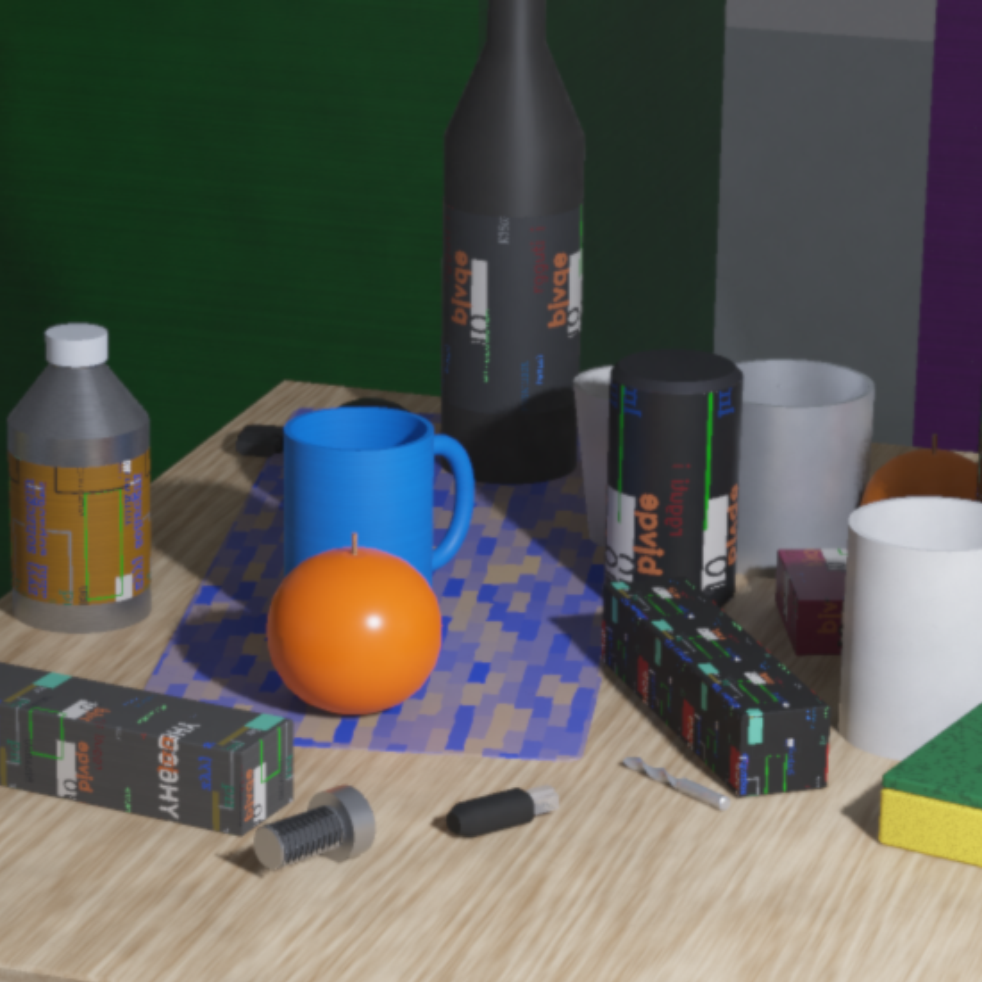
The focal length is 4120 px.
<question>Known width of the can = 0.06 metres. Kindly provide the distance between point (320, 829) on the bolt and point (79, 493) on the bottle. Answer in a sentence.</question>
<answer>It comes to 0.3 metres.</answer>
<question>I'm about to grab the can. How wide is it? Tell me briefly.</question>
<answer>Using the given value, 0.06 metres.</answer>
